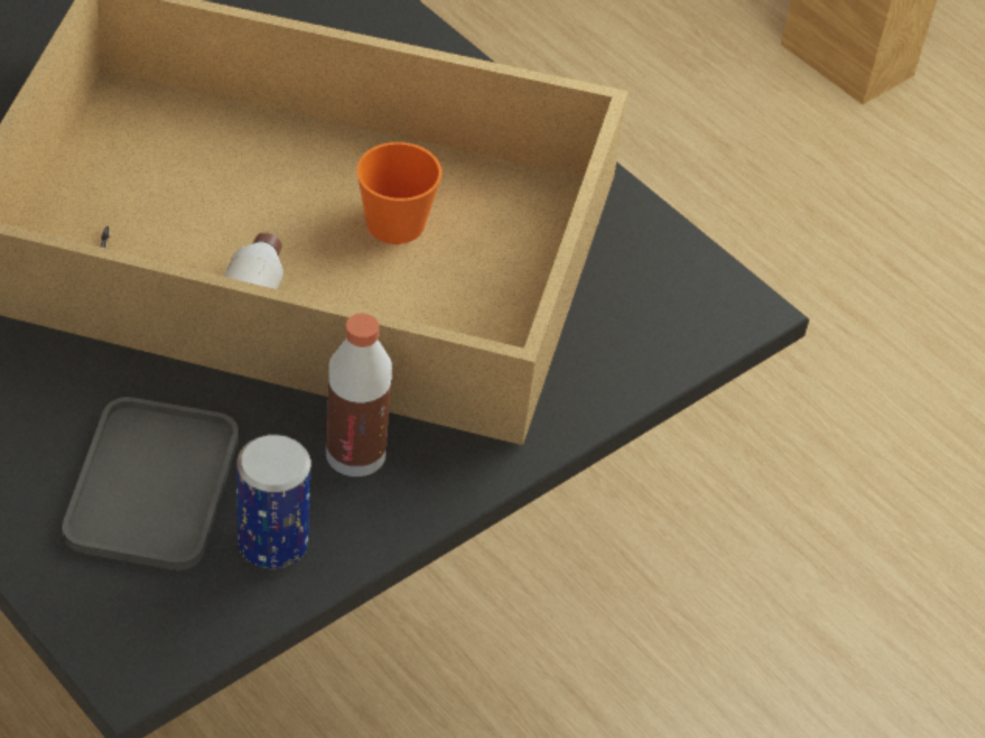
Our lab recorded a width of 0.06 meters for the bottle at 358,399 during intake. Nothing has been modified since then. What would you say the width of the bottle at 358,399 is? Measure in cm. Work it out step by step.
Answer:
Real size = 6.0 cm (as stated)
No estimate is needed, so the answer is 6.0 cm.
